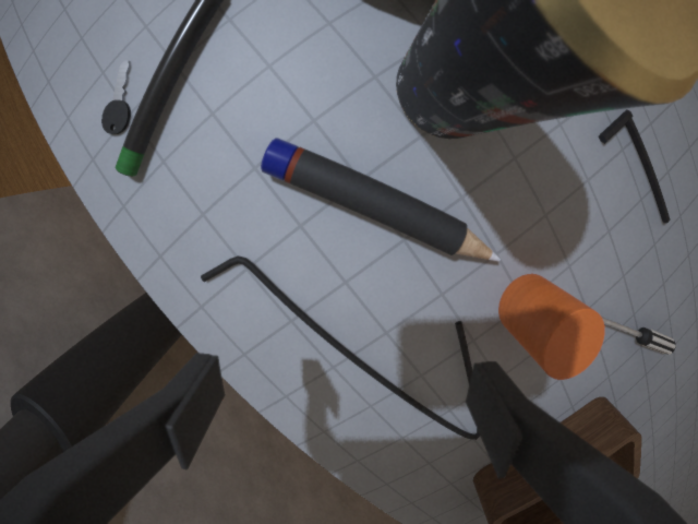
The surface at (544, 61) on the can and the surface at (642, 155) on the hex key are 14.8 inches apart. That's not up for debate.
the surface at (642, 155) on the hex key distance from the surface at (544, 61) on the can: 14.8 inches
